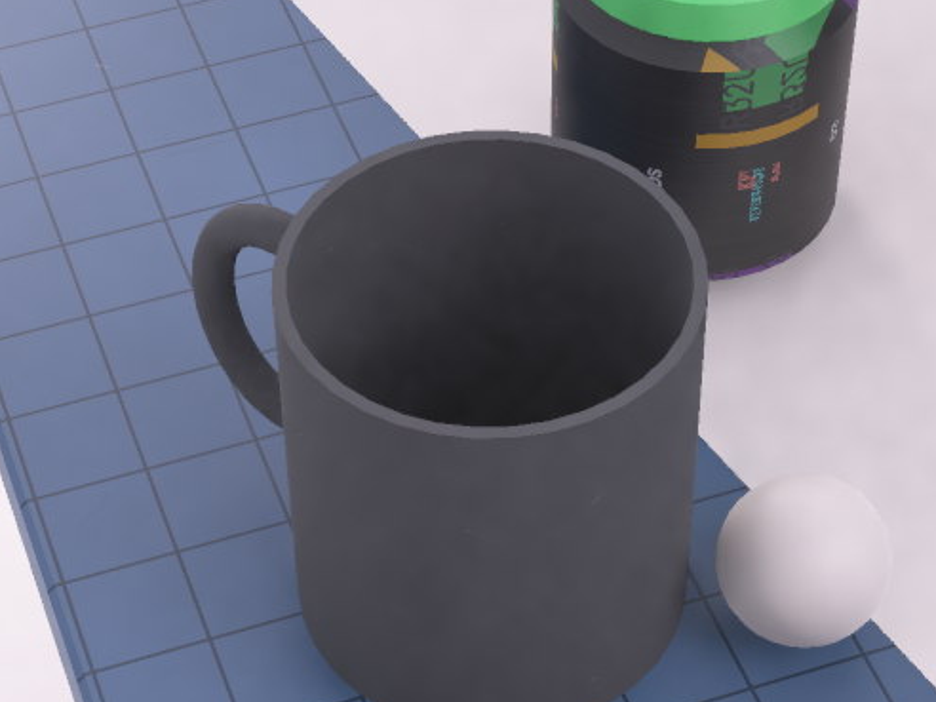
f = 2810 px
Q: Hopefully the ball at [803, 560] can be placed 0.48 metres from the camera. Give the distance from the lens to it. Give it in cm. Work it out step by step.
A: Real size ≈ 3.9 cm
Edge pixels: (725, 521), (881, 599)
Size in pixels = √((881 − 725)² + (599 − 521)²) = 174 px
Distance = focal length × real size / size in pixels = 2810 × 3.9 / 174 = 63.0 cm
